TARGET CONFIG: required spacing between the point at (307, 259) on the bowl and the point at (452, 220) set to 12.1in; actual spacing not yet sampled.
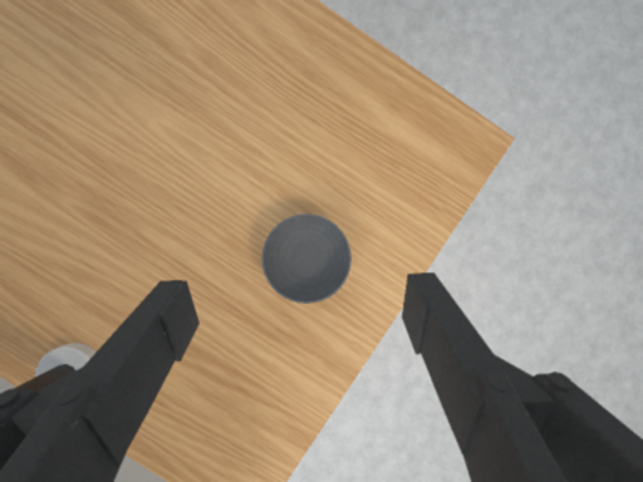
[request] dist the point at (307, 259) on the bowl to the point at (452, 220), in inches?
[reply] 9.8in
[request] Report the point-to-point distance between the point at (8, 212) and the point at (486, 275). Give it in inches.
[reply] 63.6in
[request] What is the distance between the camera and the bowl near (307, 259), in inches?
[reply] 18.1in
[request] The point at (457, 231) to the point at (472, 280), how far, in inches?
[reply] 9.8in
